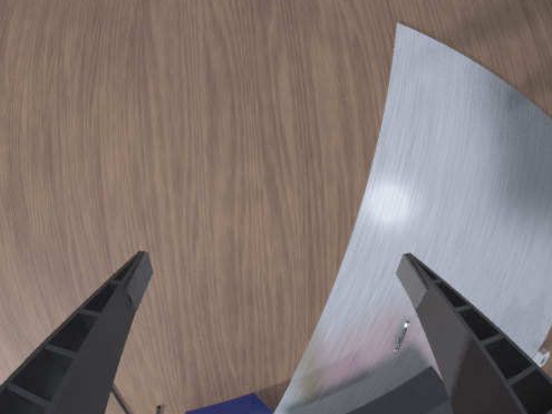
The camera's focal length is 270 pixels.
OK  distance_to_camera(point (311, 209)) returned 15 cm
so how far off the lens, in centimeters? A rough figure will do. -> 15 cm.
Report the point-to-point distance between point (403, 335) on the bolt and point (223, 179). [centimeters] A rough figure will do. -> Approx. 15 cm.
